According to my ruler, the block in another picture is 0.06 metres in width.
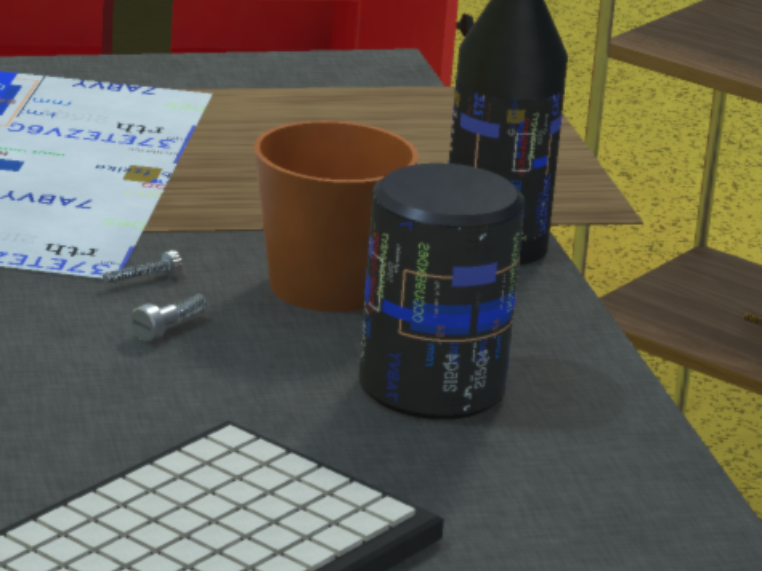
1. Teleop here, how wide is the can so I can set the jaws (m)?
Something like 0.07 metres.
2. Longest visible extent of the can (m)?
I'd put the can at 0.13 metres.
